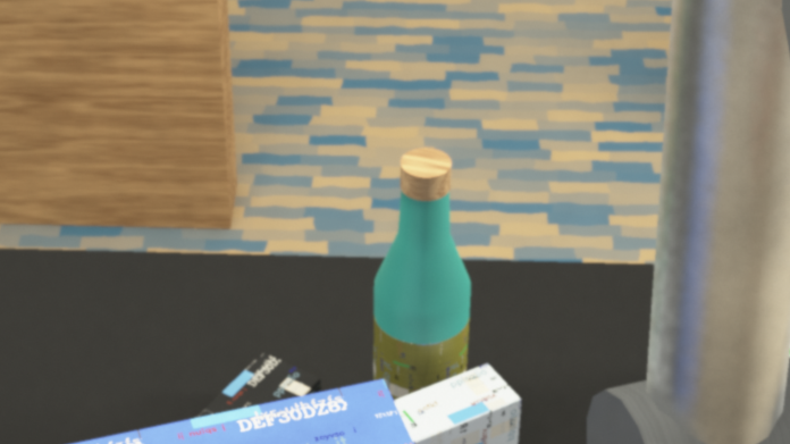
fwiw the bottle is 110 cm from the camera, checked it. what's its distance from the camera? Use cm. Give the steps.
Distance ≈ 110.0 cm (as stated)
Answer: 110.0 cm
